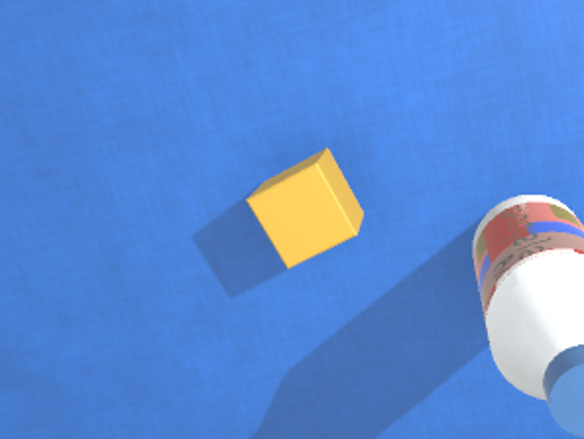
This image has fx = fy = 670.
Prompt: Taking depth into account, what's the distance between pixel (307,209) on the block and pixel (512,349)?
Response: 0.128 m.

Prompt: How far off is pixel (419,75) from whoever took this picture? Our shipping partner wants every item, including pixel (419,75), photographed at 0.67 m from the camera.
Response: 0.347 m.

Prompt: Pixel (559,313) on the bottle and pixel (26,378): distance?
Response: 0.352 m.

